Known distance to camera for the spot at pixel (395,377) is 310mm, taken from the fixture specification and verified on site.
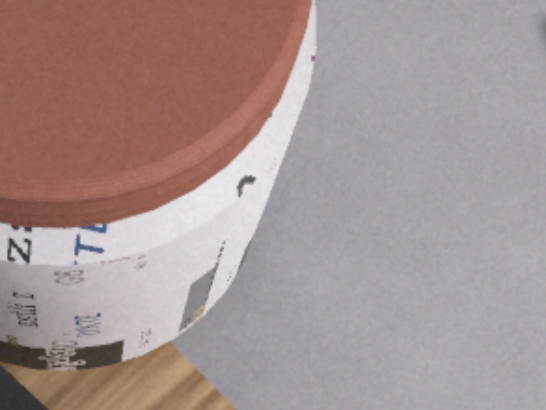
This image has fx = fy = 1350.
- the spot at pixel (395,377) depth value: 310mm.
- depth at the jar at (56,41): 206mm.
